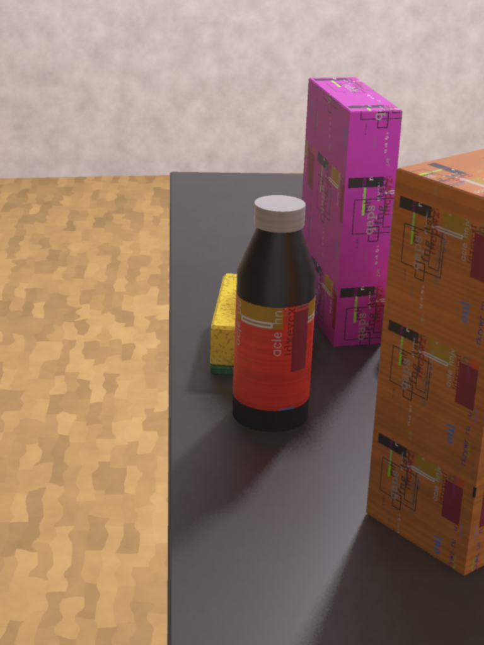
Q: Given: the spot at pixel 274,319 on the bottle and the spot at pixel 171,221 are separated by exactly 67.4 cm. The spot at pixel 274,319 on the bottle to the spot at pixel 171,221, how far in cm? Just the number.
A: 67.4
